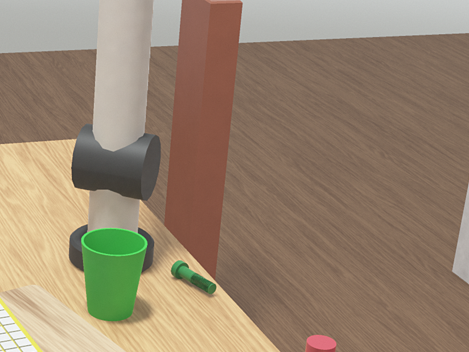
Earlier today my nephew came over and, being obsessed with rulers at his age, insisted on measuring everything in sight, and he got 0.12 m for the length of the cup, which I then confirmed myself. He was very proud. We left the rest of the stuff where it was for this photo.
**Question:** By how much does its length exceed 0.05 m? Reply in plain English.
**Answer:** That would be 0.07 m.

